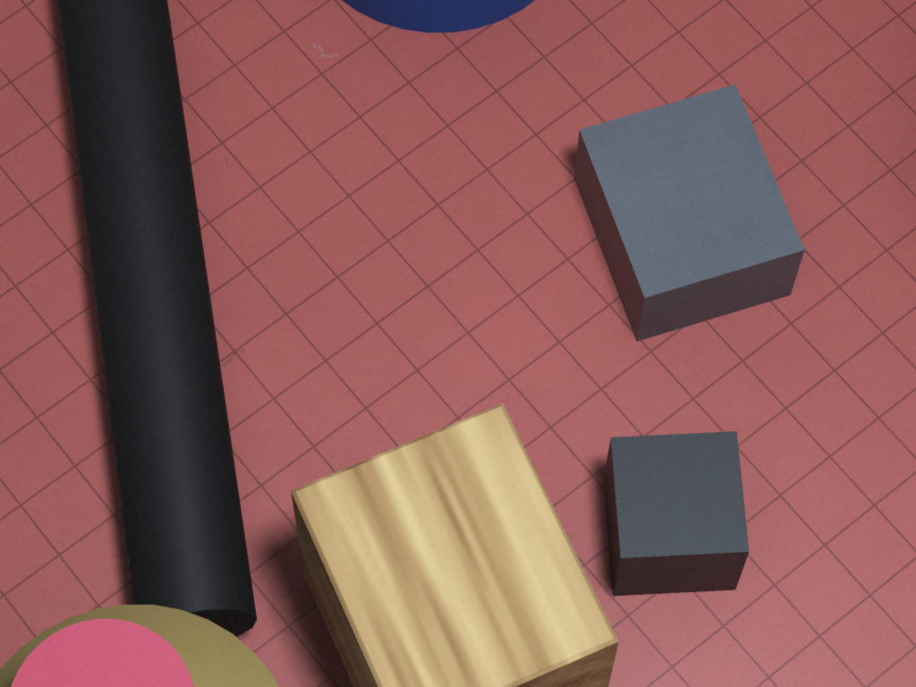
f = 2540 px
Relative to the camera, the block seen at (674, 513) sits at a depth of 52.2 cm.
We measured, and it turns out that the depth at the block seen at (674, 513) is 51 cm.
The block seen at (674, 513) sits 51 cm from the camera.
